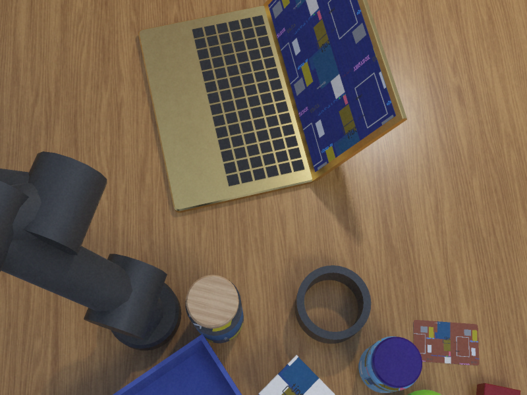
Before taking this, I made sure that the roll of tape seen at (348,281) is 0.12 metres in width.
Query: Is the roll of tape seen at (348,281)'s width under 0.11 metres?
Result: no
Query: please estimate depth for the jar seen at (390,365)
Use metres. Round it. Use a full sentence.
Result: The distance from the camera to the jar seen at (390,365) is 0.92 metres.
